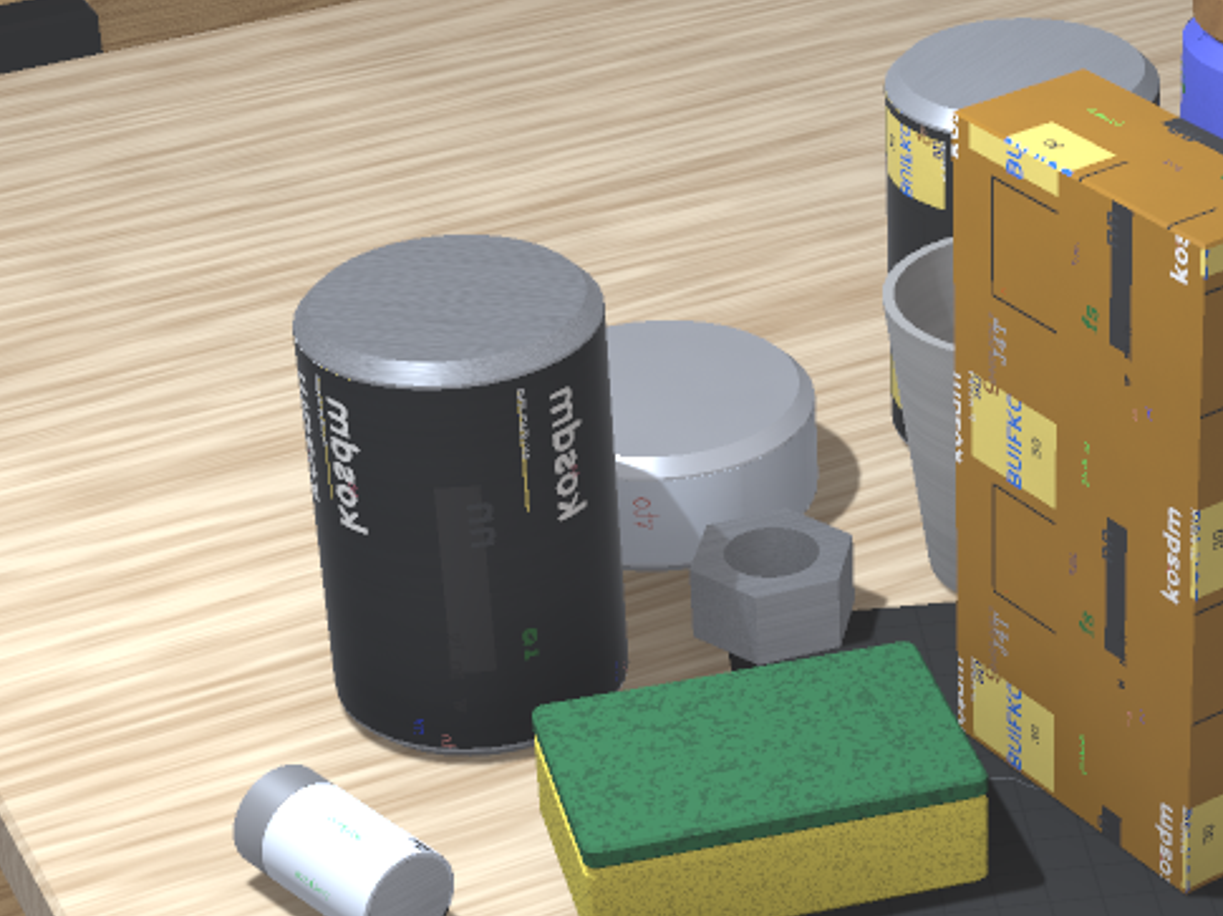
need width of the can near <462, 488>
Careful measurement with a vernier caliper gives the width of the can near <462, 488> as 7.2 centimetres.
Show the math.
Real size = 7.2 cm (given)
Answer: 7.2 cm
